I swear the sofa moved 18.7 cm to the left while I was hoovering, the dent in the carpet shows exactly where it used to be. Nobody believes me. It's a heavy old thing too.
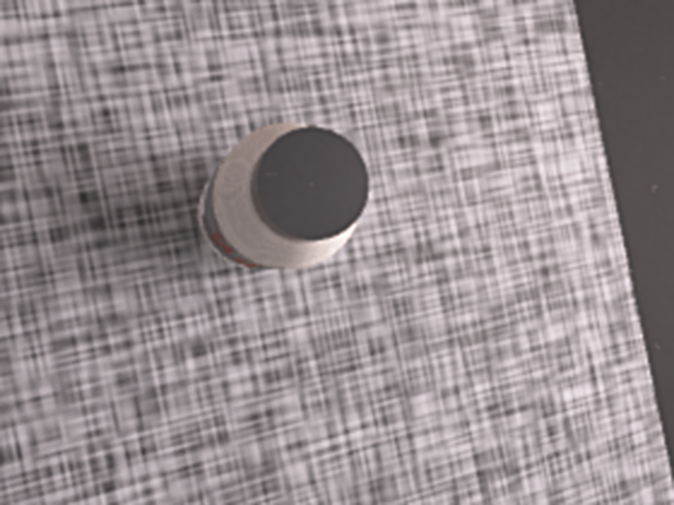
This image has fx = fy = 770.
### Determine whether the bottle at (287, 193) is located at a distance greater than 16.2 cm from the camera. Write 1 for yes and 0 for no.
1

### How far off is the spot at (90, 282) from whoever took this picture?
29.6 cm

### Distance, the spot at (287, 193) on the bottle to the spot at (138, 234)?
11.9 cm

